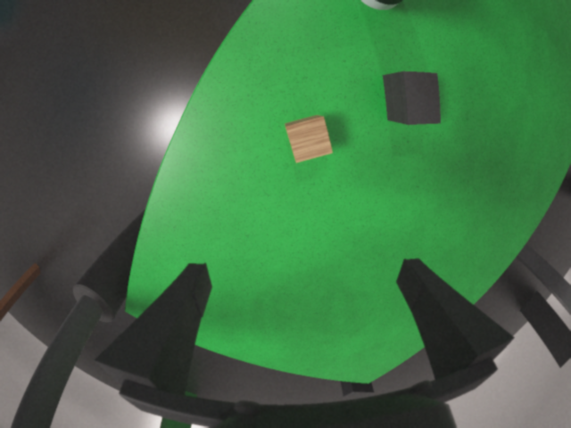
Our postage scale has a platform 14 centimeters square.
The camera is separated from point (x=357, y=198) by 22.7 centimeters.
